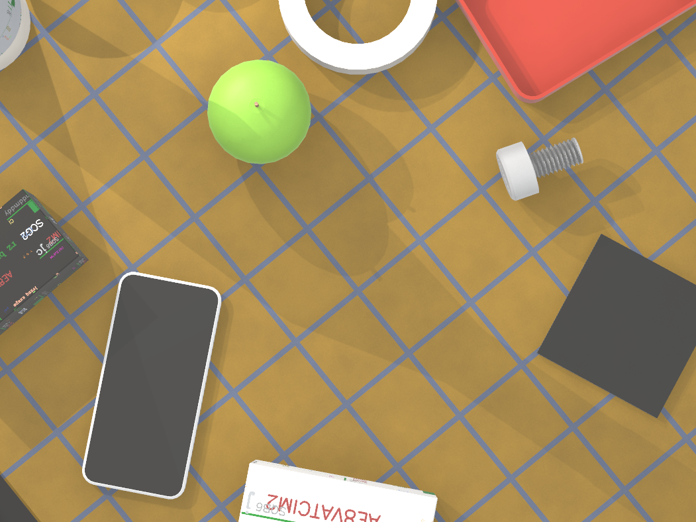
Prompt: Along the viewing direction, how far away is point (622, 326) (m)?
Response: 1.52

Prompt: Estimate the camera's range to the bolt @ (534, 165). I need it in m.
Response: 1.5

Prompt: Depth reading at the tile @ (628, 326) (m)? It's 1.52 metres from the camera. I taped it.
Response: 1.52

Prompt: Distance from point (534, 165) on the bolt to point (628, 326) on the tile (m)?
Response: 0.13

